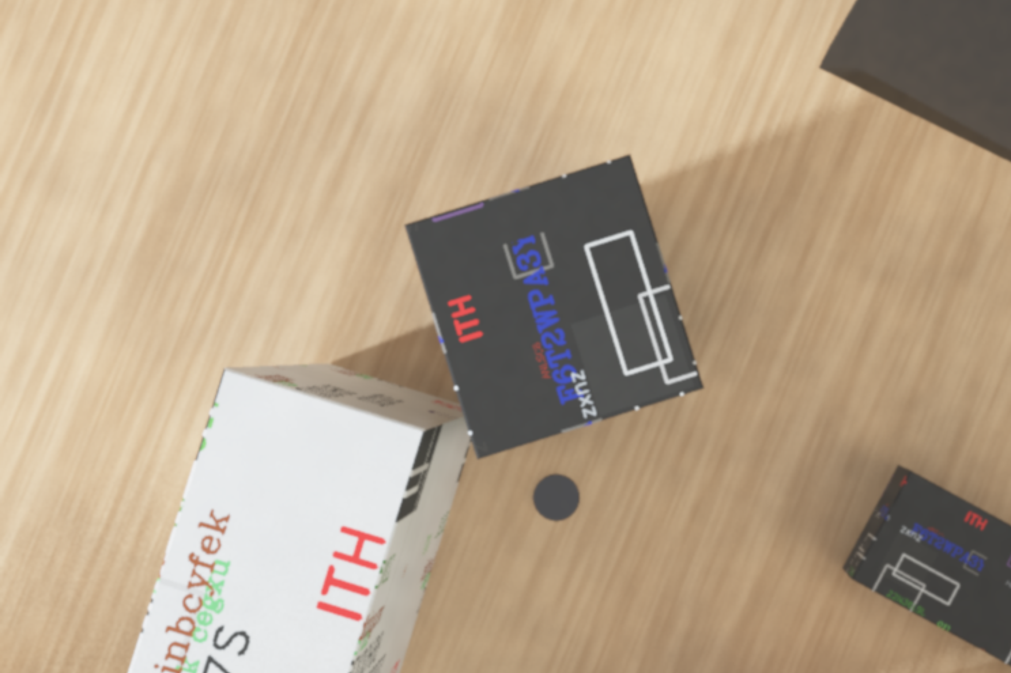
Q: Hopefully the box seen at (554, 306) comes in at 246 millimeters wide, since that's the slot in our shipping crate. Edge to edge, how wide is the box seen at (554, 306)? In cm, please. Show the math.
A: Depth ≈ 62.5 cm
Endpoints: (441, 341), (666, 271)
Span in pixels = sqrt((666 - 441)^2 + (341 - 271)^2) = 236 px
Focal length ≈ 2140 px
Real span = depth * span in pixels / focal length = 62.5 * 236 / 2140 = 6.9 cm
